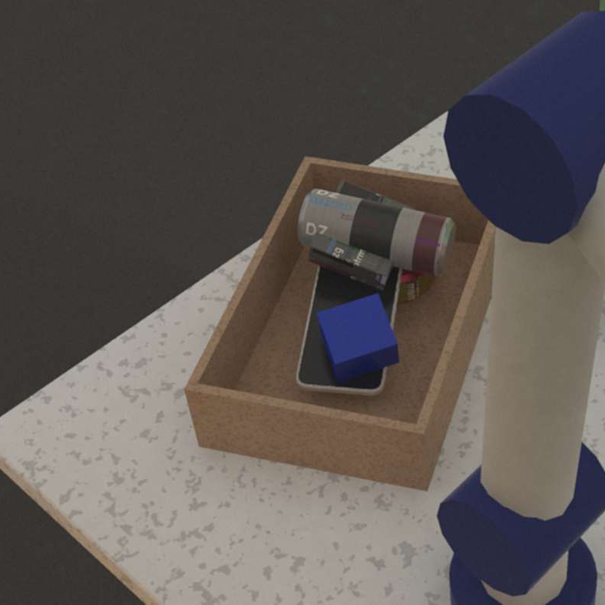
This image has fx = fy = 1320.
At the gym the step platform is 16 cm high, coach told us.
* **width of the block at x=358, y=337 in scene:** 5.6 cm
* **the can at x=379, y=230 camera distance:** 115.5 cm
